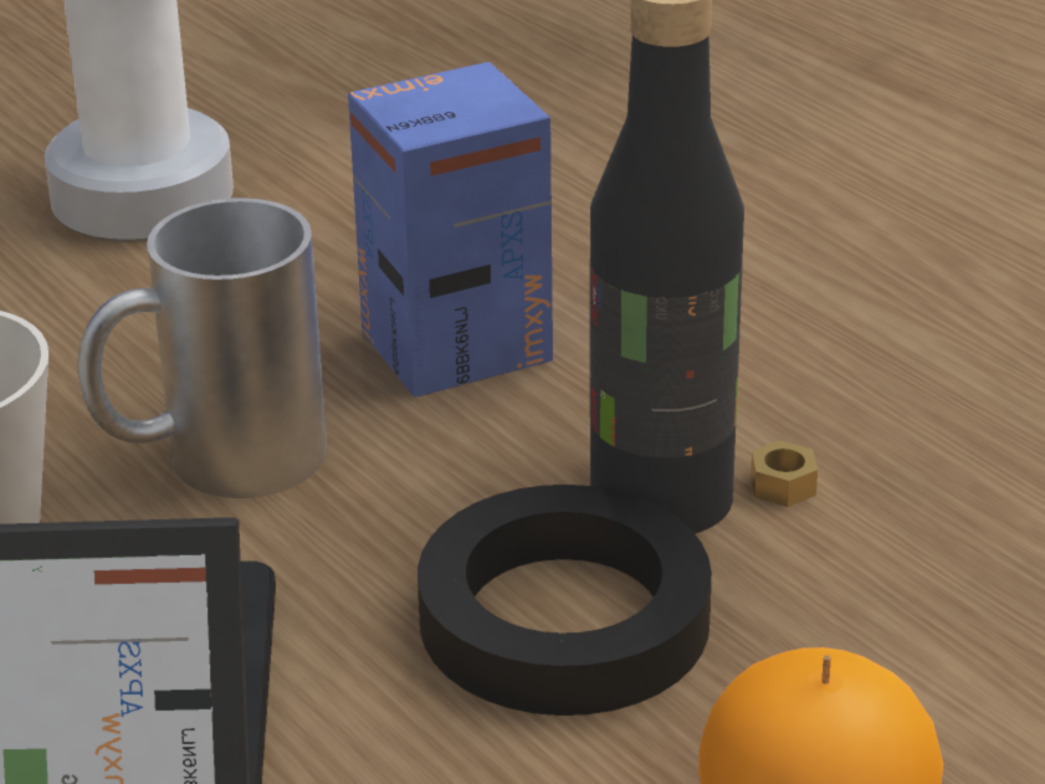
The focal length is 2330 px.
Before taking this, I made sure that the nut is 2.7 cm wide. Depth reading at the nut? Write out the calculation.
Real span ~ 2.7 cm (as stated)
Opposite edges: (751, 473), (816, 473)
Span in the image = 816 - 751 = 65 px
Depth = focal length * real span / span in the image = 2330 * 2.7 / 65 = 96.8 cm
